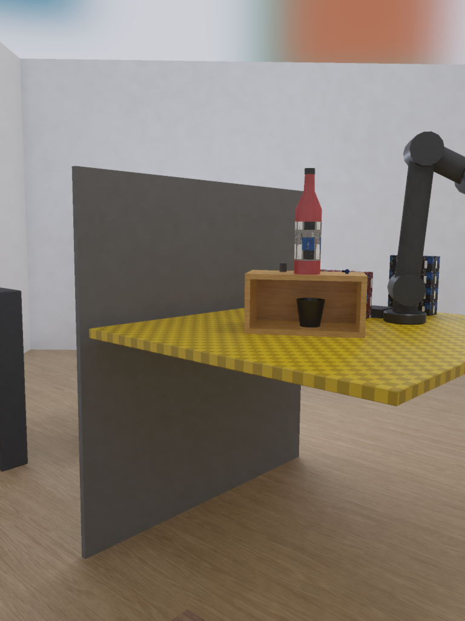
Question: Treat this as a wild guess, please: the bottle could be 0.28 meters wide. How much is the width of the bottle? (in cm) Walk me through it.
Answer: Distance from the camera ~ 162.5 cm
Edges: (295, 221), (321, 221)
Span in the image = 321 - 295 = 26 px
Focal length ~ 570 px
Physical span = distance from the camera * span in the image / focal length = 162.5 * 26 / 570 = 7.4 cm
